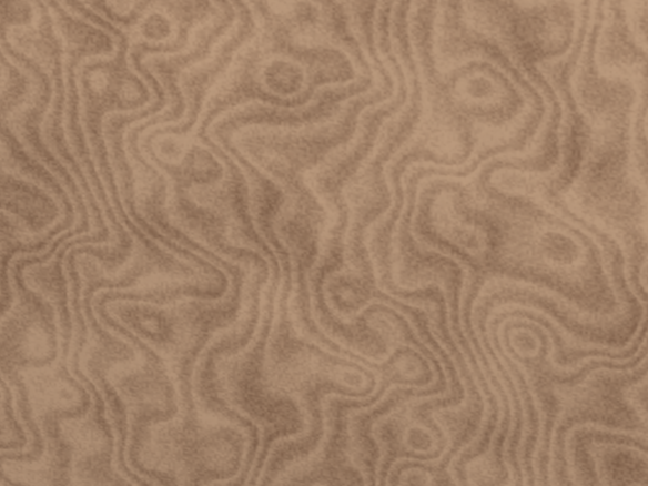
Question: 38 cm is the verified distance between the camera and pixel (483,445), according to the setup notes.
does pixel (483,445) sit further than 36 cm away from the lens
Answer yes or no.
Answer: Yes

